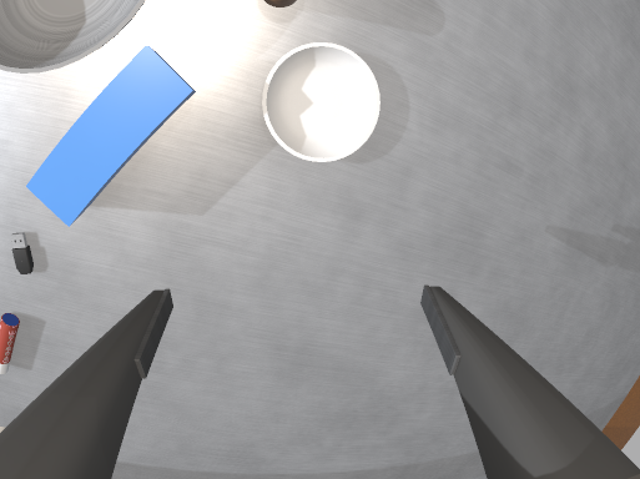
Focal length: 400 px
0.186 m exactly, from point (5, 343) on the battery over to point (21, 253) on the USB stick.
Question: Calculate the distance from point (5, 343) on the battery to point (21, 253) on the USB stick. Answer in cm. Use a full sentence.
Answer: Between point (5, 343) on the battery and point (21, 253) on the USB stick, the distance is 18.6 centimetres.

